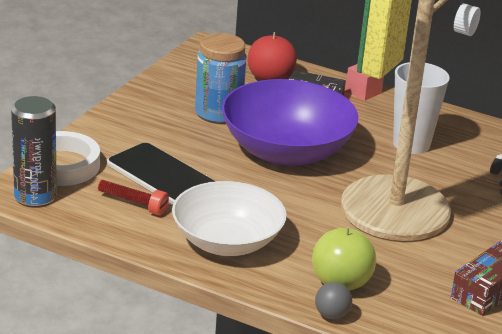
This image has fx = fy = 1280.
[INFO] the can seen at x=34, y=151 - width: 5 centimeters.
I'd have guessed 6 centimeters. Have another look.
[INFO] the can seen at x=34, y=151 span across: 5 centimeters.
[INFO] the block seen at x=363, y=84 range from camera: 193 centimeters.
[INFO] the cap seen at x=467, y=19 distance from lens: 164 centimeters.
